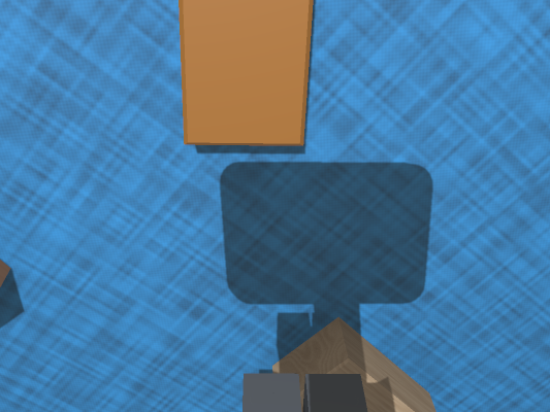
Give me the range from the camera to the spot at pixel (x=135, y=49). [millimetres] Around 196 mm.
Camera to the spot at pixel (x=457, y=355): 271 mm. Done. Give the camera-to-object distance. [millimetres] 271 mm.
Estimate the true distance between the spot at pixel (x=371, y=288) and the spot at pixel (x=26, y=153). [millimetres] Around 142 mm.
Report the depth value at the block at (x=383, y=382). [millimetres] Around 245 mm.
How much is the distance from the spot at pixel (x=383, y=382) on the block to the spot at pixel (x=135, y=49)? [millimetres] Around 158 mm.
